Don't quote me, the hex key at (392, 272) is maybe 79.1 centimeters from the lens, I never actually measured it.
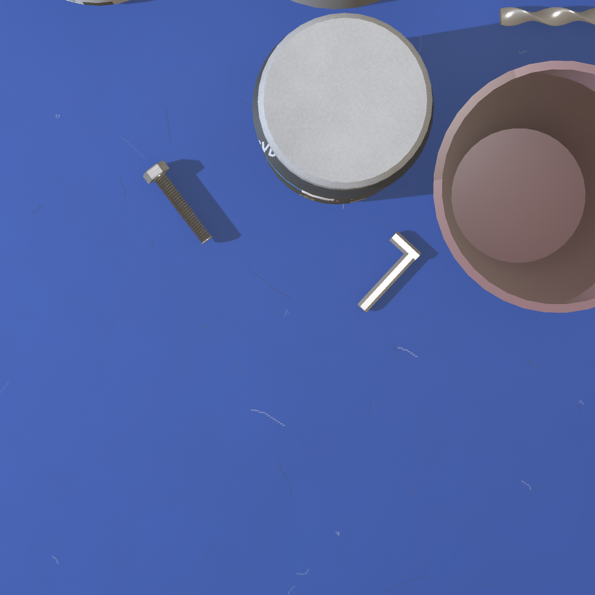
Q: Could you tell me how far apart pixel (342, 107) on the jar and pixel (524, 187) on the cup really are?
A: around 12.2 centimeters
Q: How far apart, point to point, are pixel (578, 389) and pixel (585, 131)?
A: around 10.9 centimeters
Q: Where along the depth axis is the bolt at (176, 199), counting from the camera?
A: around 48.3 centimeters
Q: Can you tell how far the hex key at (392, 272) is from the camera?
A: around 48.7 centimeters
